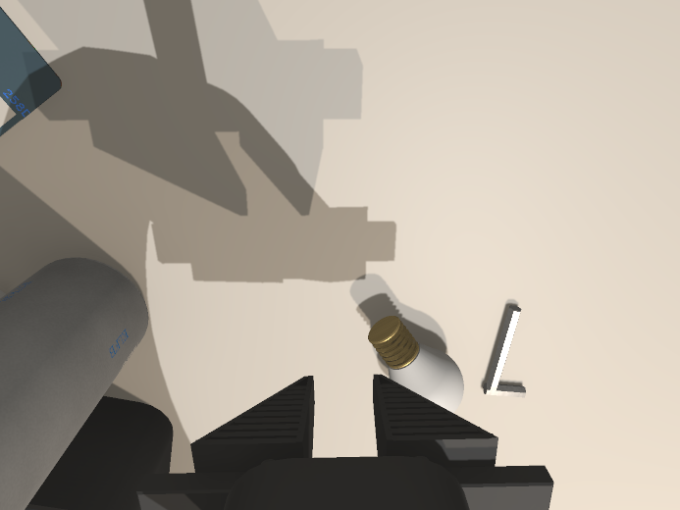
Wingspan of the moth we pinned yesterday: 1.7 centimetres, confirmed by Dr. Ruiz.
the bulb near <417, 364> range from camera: 19.2 centimetres
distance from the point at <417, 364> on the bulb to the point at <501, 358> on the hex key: 5 centimetres
